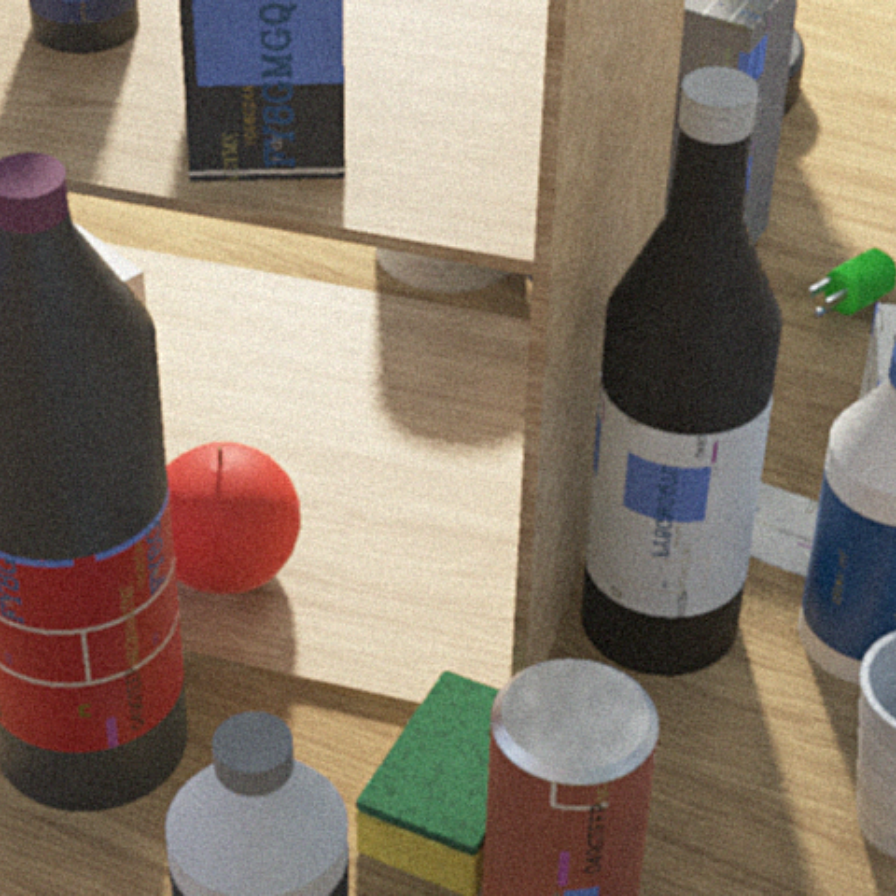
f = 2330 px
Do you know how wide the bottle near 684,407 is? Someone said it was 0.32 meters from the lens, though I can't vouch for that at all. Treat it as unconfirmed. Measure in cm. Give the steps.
Distance ≈ 100.1 cm
Edges: (601, 363), (774, 378)
Size in pixels = √((774 - 601)² + (378 - 363)²) = 174 px
Real size = distance · size in pixels / focal length = 100.1 · 174 / 2330 = 7.5 cm
